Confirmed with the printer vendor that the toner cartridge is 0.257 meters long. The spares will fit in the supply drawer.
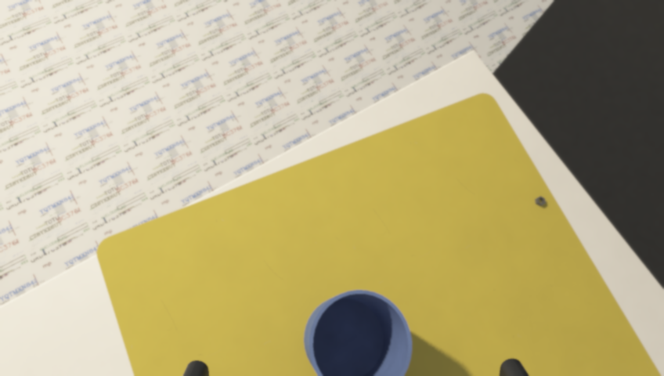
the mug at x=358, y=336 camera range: 0.423 meters
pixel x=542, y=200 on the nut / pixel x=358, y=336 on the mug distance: 0.265 meters
